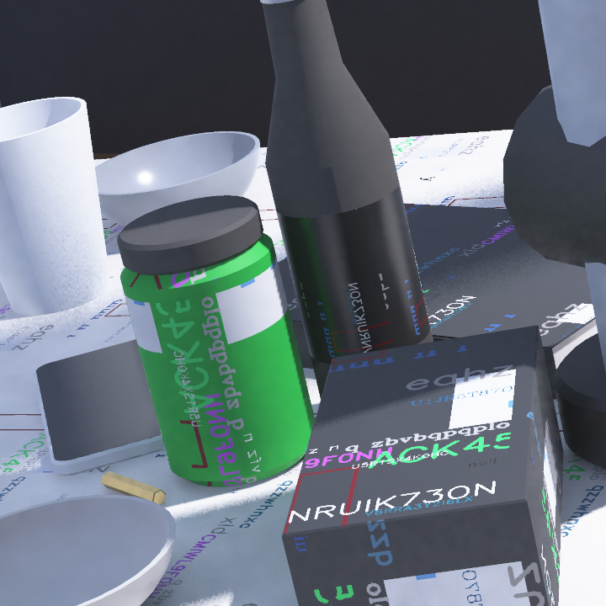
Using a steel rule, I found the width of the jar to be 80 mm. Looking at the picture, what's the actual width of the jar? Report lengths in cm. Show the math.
Real span ~ 8.0 cm (given)
There's nothing to calculate: the width is 8.0 cm.
